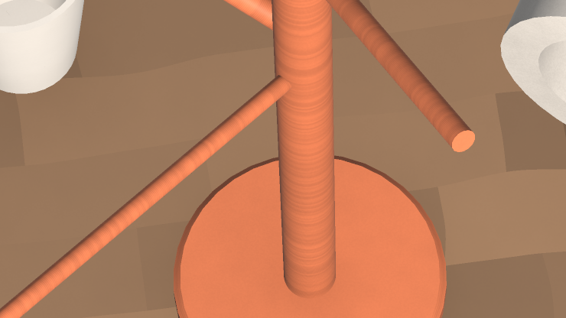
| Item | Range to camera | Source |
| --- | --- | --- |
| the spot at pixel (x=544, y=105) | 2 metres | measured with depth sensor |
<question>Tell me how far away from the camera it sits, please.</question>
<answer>2 metres</answer>
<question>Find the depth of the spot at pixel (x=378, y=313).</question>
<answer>2.06 metres</answer>
